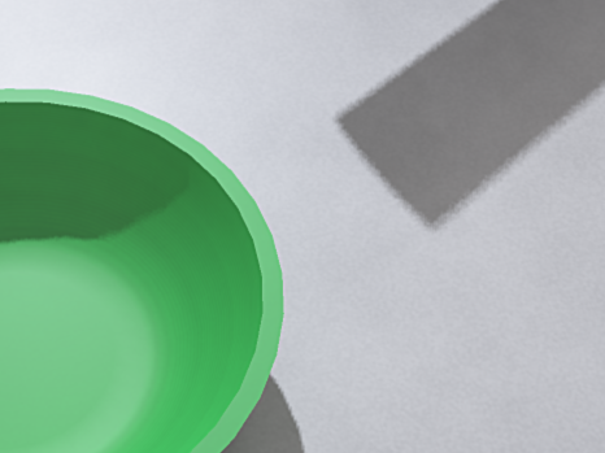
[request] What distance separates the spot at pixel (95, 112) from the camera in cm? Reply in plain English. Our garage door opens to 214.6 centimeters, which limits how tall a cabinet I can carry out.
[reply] It's 20.9 centimeters away.
